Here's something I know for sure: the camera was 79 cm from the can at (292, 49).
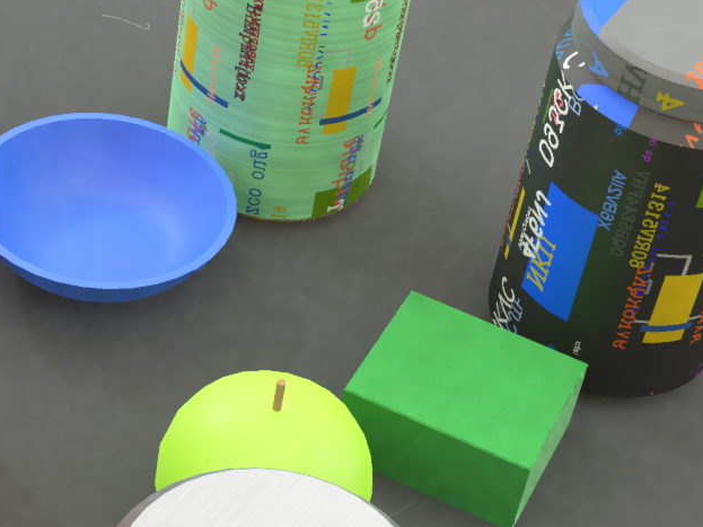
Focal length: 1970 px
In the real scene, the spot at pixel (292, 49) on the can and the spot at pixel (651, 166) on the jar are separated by 16 cm, point to point.
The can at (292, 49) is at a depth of 79 cm.
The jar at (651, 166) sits 72 cm from the camera.
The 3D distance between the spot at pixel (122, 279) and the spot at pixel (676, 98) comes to 24 cm.
